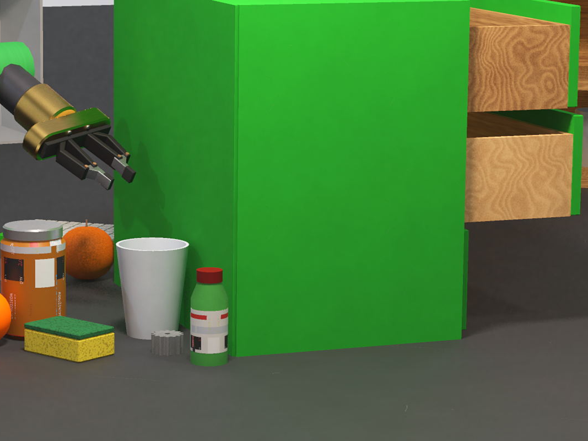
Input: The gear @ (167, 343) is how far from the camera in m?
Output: 2.65 metres
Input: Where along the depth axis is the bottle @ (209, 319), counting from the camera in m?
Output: 2.6 metres
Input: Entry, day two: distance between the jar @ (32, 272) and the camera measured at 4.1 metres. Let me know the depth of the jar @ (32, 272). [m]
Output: 4.1 metres
